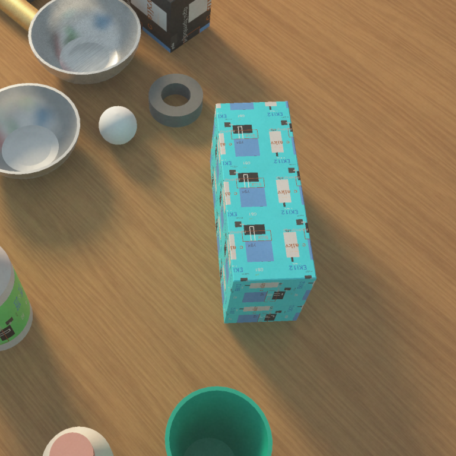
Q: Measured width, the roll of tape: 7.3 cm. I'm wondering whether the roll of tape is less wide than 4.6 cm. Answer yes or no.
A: No
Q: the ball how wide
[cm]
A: 4.9
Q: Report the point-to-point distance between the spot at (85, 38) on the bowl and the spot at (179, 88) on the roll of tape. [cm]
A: 17.1
